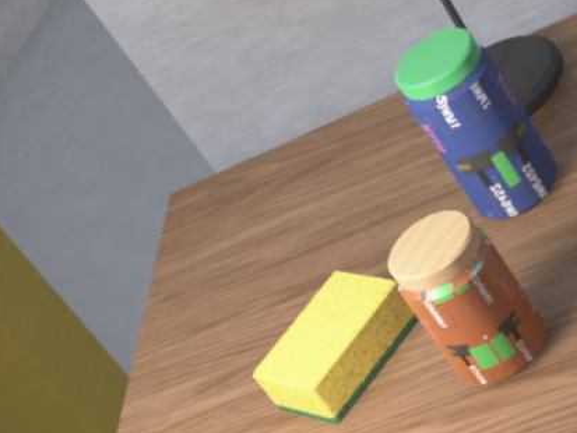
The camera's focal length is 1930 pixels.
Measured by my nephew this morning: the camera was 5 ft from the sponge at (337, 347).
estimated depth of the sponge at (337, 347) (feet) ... 5
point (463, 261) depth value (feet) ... 5
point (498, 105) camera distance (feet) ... 5
